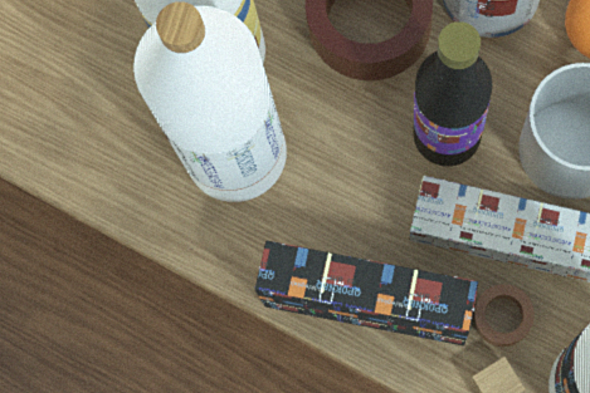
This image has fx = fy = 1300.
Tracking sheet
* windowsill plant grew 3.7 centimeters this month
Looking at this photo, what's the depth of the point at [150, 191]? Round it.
~114 centimeters
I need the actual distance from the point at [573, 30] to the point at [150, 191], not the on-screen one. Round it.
~39 centimeters
